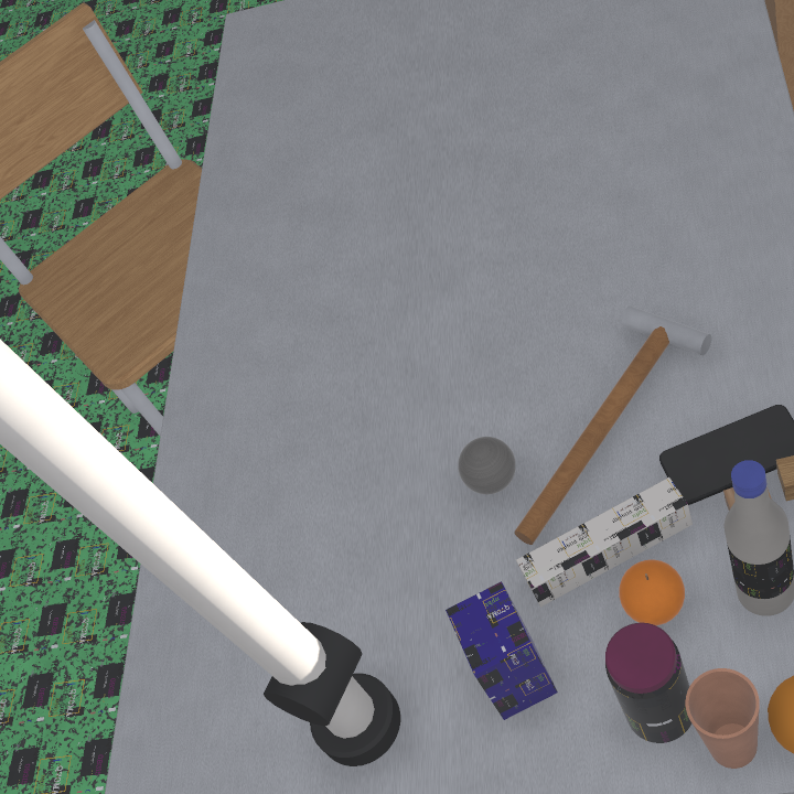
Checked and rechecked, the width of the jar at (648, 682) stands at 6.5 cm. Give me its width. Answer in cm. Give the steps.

Actual size = 6.5 cm (from the question)
No estimate is needed, so the answer is 6.5 cm.
